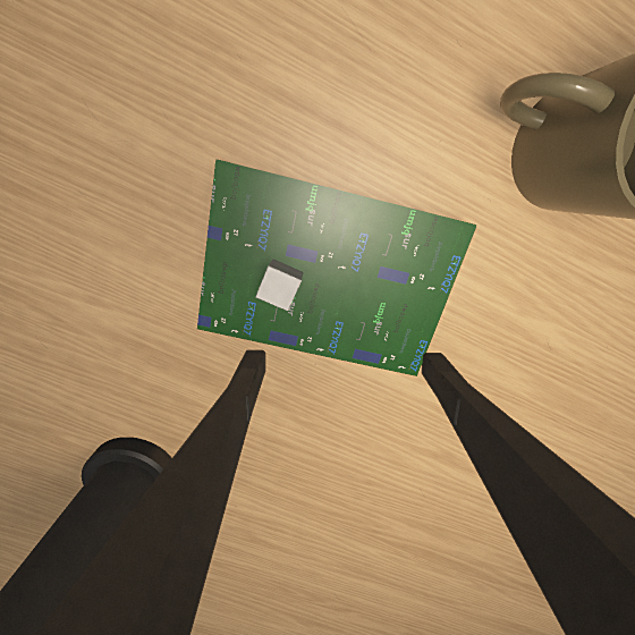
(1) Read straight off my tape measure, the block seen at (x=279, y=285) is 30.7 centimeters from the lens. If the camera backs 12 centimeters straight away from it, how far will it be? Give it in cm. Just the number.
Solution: 42.7
